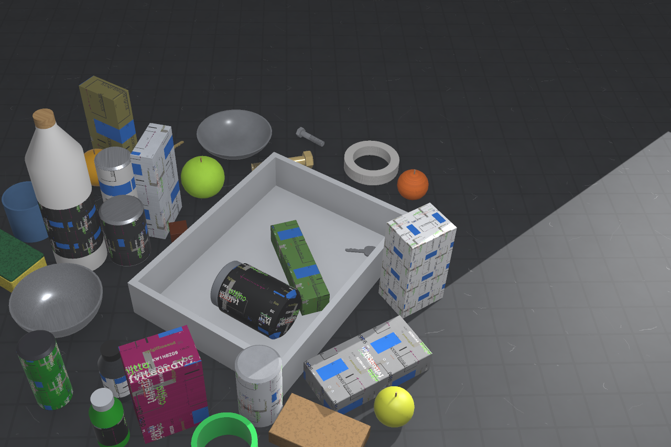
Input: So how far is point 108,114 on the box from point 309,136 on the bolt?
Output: 0.41m
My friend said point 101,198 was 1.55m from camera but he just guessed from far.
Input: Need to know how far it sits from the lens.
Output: 1.52m
